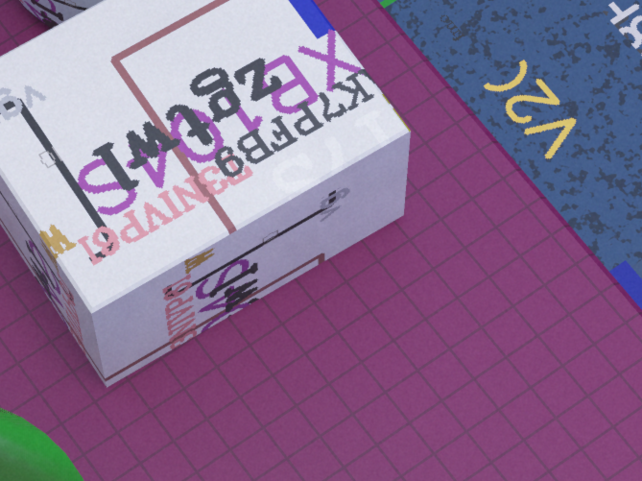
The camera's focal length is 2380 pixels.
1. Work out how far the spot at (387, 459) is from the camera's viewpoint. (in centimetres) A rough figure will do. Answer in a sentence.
The depth is 55 centimeters.
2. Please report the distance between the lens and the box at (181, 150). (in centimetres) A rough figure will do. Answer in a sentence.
It's 54 centimeters away.
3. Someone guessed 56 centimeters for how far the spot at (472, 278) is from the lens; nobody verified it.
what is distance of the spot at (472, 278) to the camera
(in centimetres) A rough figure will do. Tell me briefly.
About 57 centimeters.
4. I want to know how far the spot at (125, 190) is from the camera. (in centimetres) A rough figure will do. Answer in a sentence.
The camera is 53 centimeters from the spot at (125, 190).
